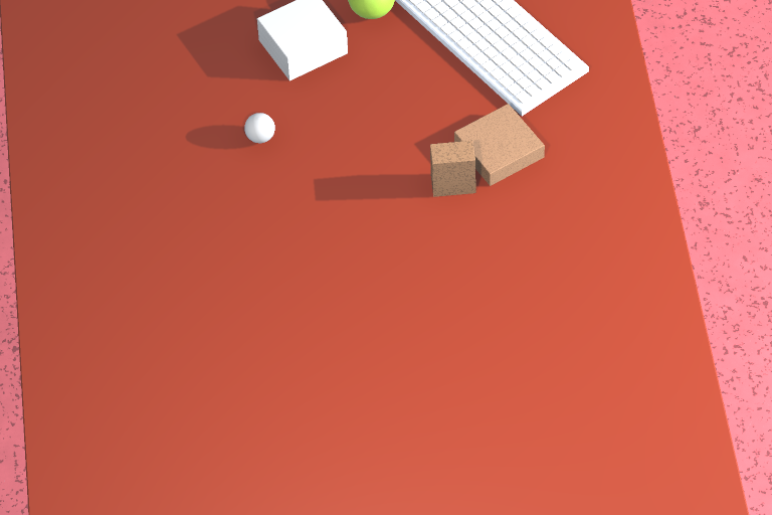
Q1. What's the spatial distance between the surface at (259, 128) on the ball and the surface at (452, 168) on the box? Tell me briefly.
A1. roughly 0.29 metres

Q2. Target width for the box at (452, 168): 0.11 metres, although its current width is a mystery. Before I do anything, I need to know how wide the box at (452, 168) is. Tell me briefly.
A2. About 0.06 metres across.

